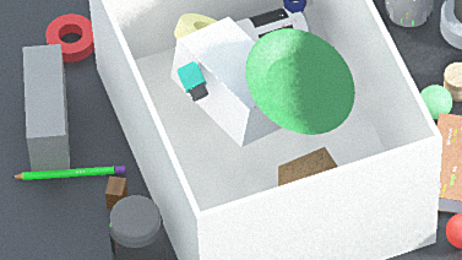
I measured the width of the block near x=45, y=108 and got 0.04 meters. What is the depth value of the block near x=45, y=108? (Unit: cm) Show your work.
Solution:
Physical size ≈ 4.0 cm (your figure)
Opposite edges: (26, 109), (66, 106)
Size in the image = √((66 − 26)² + (109 − 106)²) = 40 px
Focal length ≈ 2640 px
Depth = focal length × physical size / size in the image = 2640 × 4.0 / 40 = 264.0 cm
